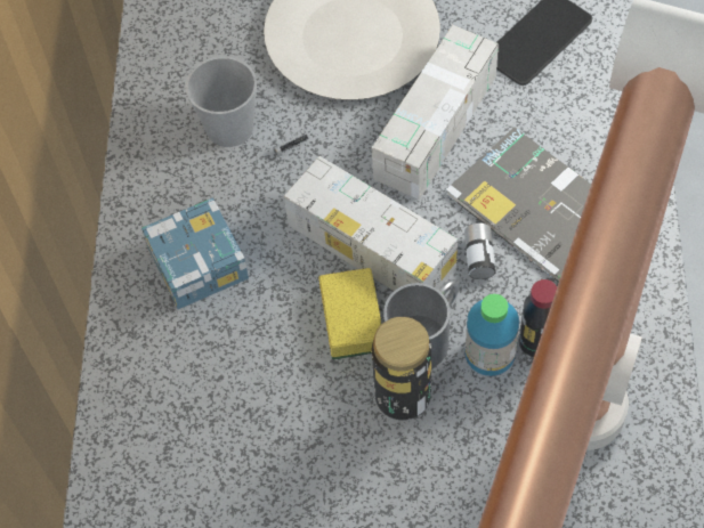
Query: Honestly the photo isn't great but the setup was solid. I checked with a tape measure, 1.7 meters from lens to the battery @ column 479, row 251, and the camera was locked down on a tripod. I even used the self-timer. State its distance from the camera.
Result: 1.7 meters
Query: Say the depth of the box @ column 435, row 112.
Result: 1.8 meters
